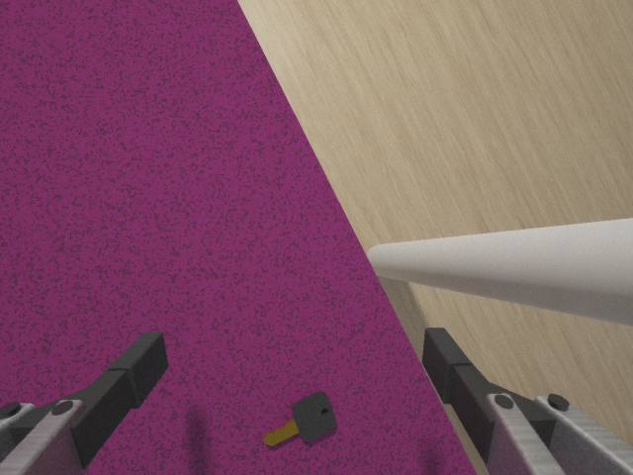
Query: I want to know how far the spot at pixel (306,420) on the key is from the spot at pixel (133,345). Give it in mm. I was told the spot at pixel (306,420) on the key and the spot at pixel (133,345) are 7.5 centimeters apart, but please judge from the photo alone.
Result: about 94 mm
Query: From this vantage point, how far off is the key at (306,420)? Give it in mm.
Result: about 147 mm
